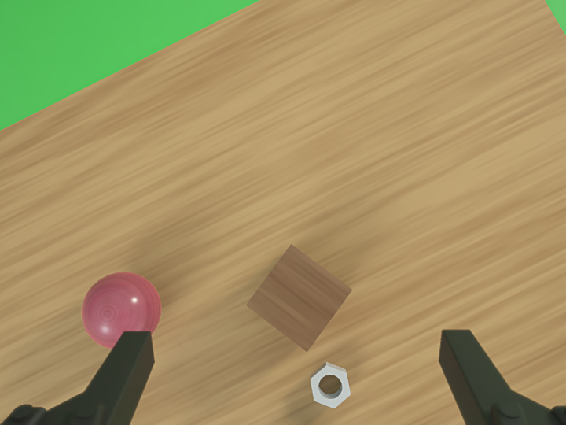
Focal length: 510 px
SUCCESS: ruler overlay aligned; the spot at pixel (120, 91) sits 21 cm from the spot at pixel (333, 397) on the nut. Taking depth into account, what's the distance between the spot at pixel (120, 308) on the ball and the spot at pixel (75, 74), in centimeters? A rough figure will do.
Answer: It comes to 15 cm.
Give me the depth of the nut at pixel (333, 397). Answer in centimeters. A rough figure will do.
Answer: It's 27 cm away.
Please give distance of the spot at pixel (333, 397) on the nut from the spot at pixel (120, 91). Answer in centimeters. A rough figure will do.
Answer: It comes to 21 cm.
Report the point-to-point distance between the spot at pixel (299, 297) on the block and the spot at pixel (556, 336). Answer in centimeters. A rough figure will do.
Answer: I get 14 cm.
